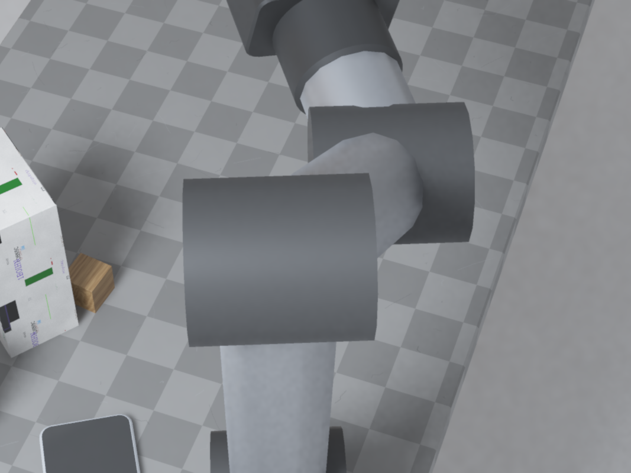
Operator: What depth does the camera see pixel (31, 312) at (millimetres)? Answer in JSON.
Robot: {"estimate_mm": 1210}
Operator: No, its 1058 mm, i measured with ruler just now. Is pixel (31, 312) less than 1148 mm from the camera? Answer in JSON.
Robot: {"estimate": true}
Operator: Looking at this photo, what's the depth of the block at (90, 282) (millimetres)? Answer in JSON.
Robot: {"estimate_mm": 1092}
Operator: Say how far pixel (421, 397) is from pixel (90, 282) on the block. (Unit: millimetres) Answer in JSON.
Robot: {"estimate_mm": 252}
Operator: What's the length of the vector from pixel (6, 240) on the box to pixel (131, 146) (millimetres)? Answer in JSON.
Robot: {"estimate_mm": 240}
